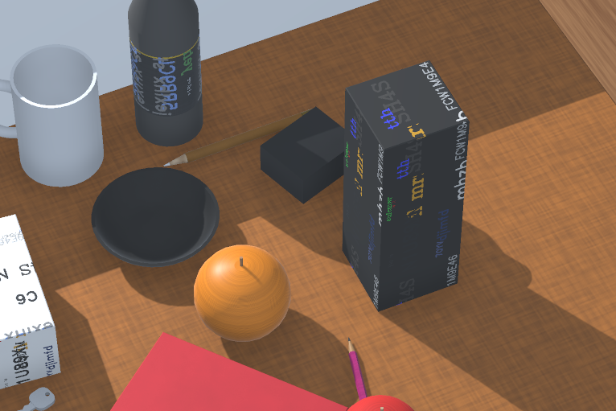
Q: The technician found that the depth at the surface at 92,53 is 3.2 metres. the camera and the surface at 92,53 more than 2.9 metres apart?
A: yes
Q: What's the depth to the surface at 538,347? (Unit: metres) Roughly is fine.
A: 2.6 metres
